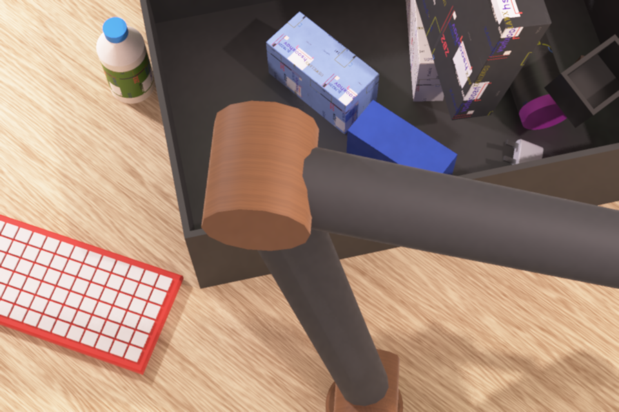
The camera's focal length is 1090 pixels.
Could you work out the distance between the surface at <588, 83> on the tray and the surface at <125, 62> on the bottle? ~57 centimeters
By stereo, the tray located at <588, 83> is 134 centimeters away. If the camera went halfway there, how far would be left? 67 centimeters
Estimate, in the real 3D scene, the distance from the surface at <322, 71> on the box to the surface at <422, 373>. ~40 centimeters
